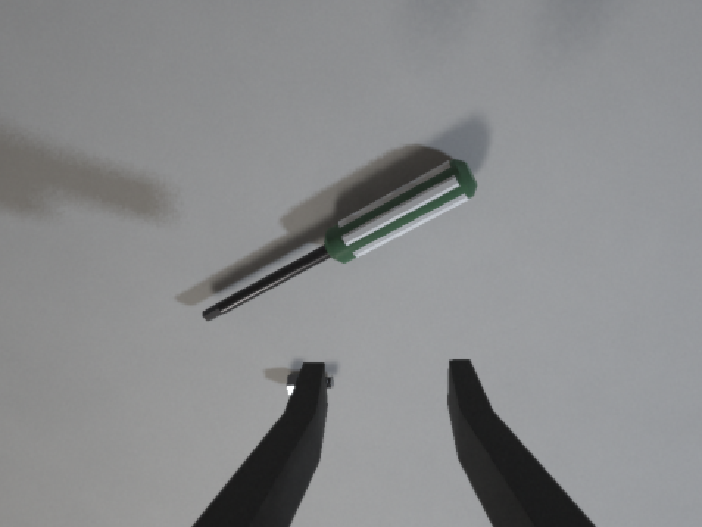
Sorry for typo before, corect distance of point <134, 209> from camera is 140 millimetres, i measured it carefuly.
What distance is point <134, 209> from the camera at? 140 millimetres
